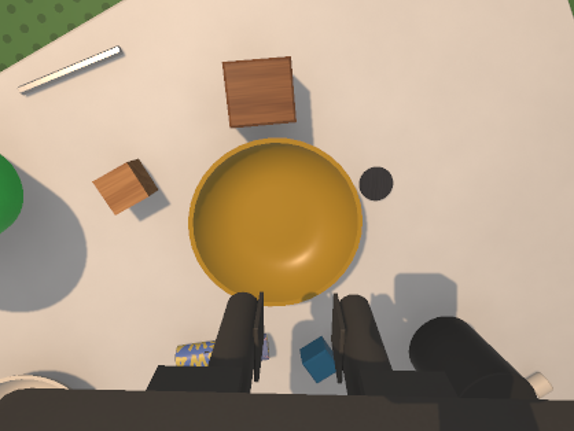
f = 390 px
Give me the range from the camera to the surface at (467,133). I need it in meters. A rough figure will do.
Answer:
0.27m
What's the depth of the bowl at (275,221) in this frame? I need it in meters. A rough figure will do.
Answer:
0.27m
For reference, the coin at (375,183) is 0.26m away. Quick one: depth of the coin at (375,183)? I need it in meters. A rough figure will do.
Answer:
0.26m
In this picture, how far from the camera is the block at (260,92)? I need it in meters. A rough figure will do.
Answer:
0.2m
